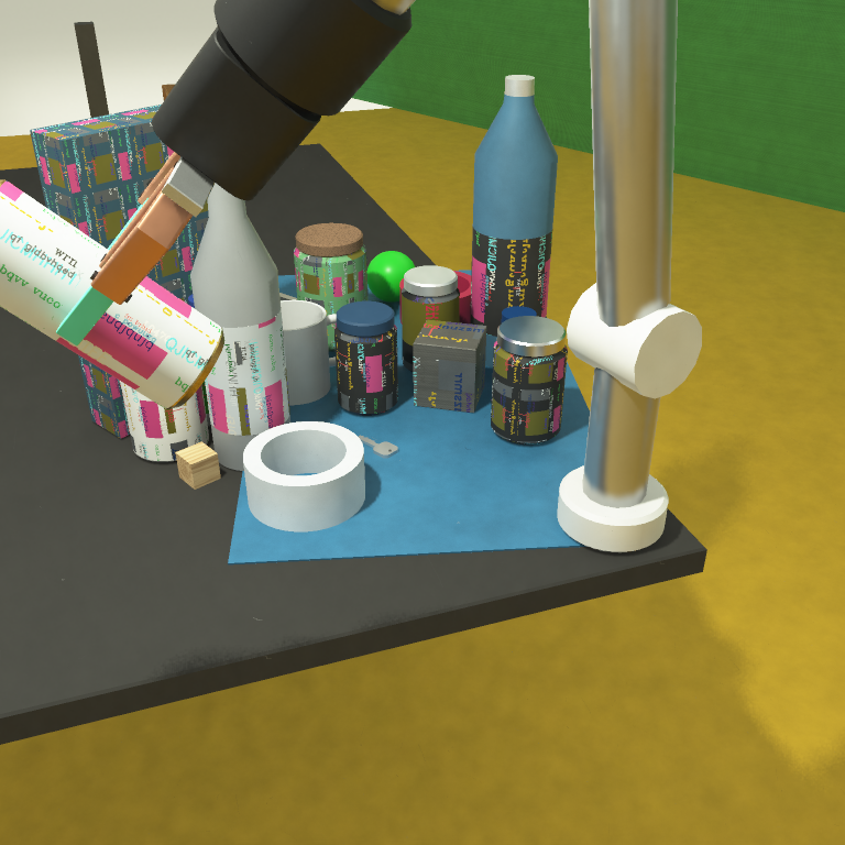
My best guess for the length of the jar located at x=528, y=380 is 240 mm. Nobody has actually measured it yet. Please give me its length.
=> It measures roughly 125 mm.
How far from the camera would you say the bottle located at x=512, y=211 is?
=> 970 mm.
